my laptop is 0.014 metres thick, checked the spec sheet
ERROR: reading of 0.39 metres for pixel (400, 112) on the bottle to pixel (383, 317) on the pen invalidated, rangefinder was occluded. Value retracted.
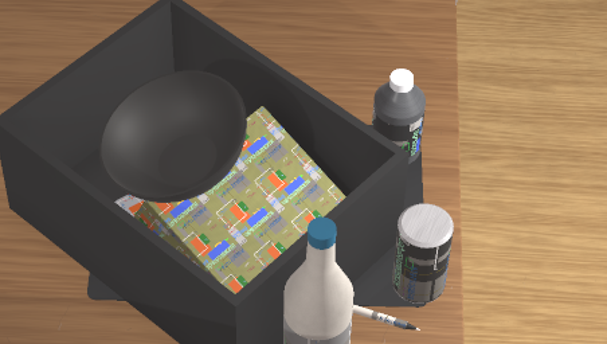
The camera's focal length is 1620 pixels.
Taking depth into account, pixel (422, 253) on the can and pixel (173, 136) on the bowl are 0.34 metres apart.
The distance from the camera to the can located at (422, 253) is 1.91 metres.
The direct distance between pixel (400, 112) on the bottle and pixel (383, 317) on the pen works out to 0.27 metres.
